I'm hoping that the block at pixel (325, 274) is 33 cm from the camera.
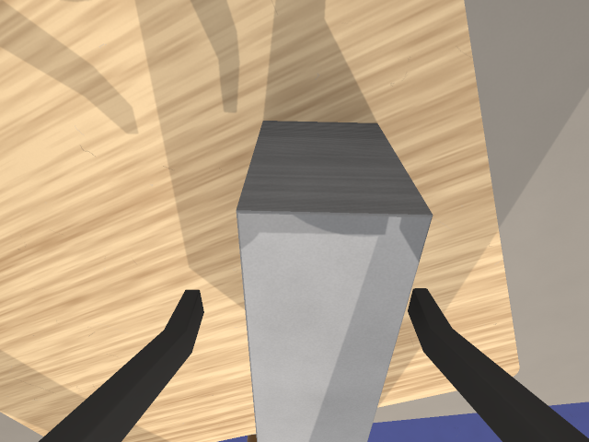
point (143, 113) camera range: 15 cm
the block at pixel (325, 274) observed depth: 9.8 cm
